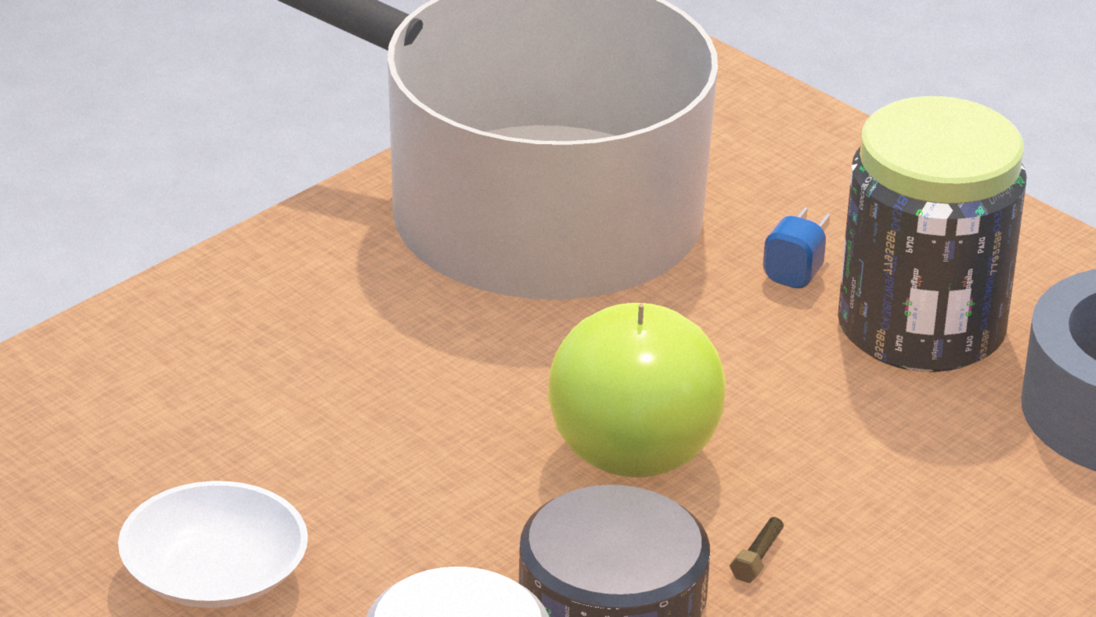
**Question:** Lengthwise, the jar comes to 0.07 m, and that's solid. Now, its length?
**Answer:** 0.07 m

